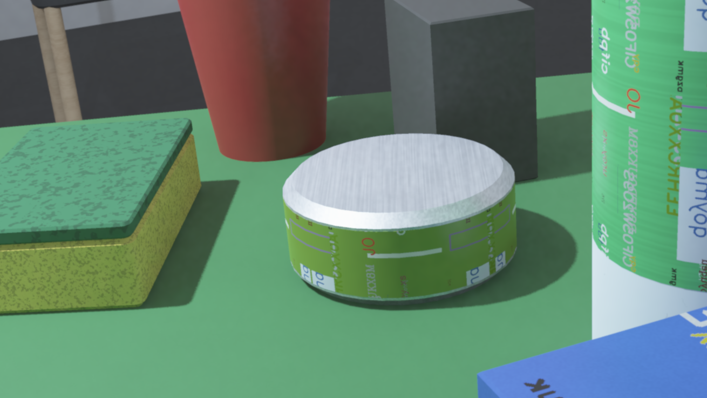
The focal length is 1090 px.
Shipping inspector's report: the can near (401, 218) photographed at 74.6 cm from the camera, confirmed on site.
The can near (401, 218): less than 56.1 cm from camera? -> nope
